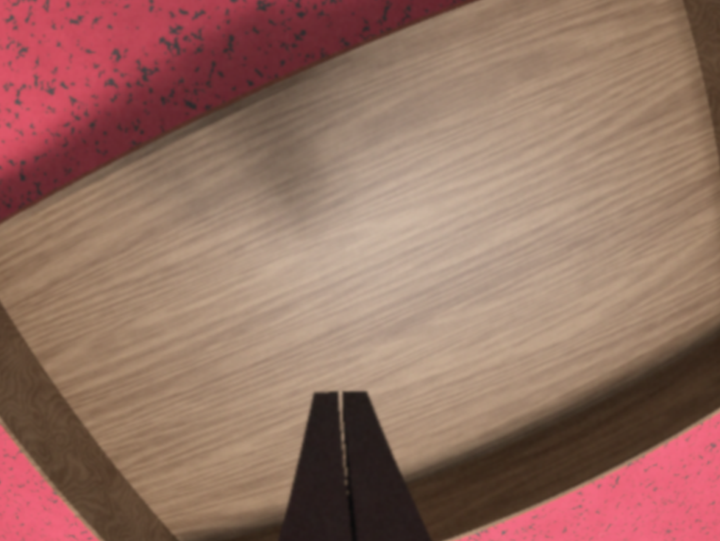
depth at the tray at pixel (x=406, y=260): 21.1cm.
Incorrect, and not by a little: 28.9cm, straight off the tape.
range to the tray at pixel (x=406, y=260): 28.9cm.
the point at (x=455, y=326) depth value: 30.7cm.
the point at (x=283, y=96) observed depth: 25.1cm.
